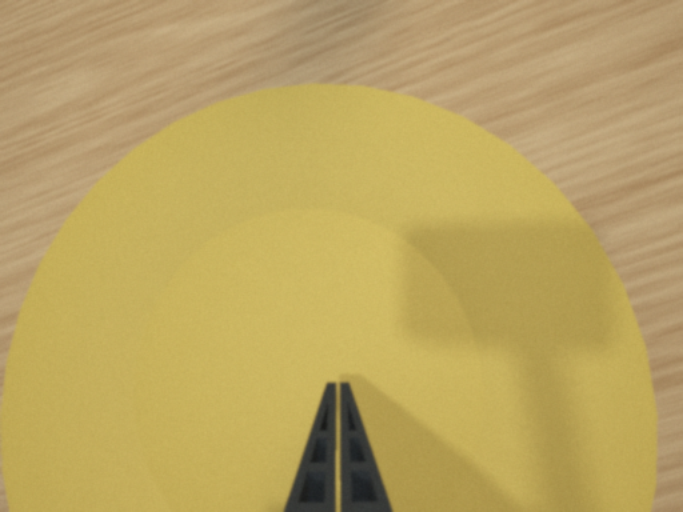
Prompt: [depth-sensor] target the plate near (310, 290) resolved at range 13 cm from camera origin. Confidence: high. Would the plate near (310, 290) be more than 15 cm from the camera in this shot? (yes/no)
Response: No

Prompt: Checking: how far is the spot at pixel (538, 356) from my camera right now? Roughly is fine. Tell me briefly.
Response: It's 11 cm away.

